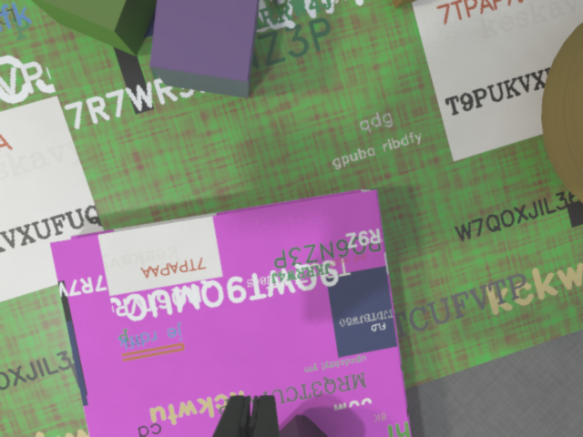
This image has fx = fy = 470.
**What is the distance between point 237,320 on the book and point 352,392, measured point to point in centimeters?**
6.2 centimetres

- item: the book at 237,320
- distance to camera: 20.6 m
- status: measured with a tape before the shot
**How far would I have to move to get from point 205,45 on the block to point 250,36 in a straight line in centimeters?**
1.8 centimetres

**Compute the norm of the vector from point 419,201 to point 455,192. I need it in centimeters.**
1.9 centimetres

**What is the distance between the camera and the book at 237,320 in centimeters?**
About 20.6 centimetres, going by the photo. Is 20.6 m a typo?

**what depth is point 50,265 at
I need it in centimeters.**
22.1 centimetres

